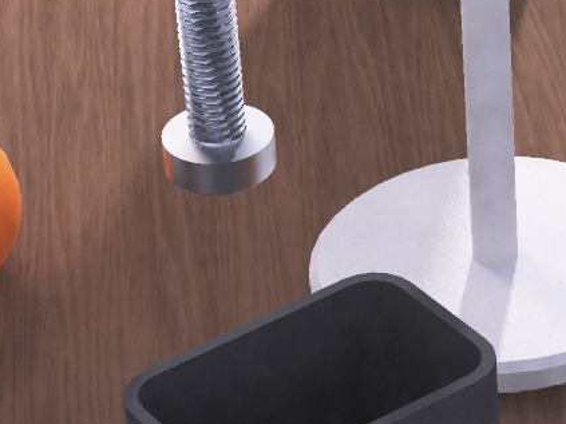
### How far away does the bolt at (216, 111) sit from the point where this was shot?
~42.9 in

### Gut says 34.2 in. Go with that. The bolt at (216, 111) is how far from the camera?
~42.9 in

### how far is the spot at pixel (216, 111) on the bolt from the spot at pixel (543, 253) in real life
~6.2 in

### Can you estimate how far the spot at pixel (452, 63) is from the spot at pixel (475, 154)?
~6.8 in

